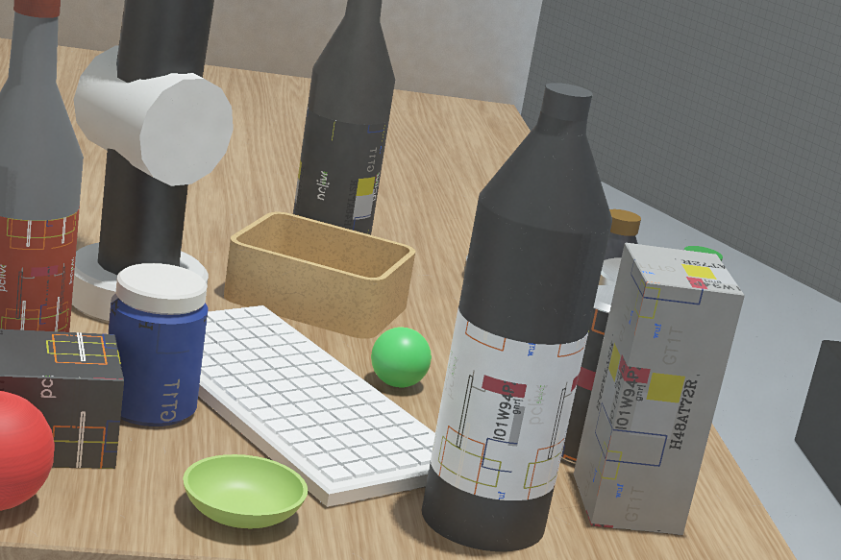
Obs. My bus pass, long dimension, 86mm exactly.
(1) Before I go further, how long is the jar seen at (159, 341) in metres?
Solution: Approximately 0.118 metres.
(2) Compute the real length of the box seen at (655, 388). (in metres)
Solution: Approximately 0.202 metres.
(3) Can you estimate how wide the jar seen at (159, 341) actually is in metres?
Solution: Approximately 0.062 metres.
